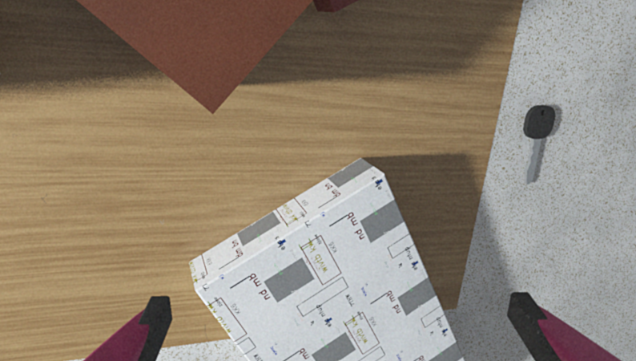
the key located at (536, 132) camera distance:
0.317 meters
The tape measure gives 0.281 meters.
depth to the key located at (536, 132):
0.281 meters
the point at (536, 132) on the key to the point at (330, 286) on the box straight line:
0.15 meters
